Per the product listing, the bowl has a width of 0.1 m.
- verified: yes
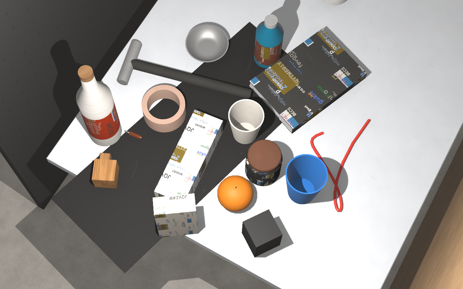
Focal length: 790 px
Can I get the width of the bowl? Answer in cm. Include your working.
Actual size = 10.0 cm, as given
Answer: 10.0 cm
